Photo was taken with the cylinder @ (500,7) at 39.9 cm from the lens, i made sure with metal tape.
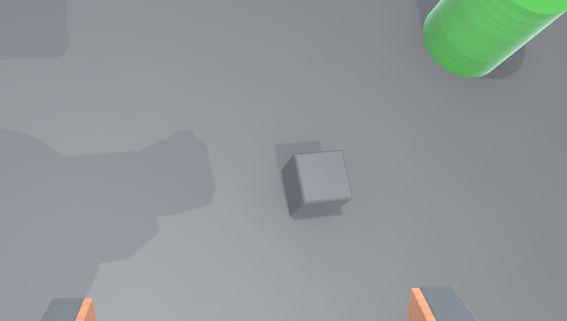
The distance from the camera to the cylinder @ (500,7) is 39.9 cm.
